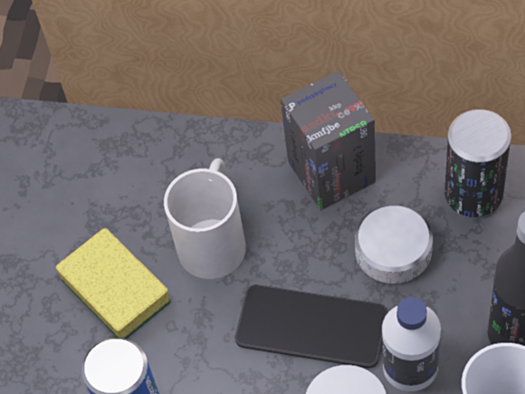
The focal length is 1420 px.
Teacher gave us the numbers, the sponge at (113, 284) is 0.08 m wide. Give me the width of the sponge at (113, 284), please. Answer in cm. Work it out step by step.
Actual size: about 8.0 cm (from the question)
There's nothing to calculate: the width is 8.0 cm.
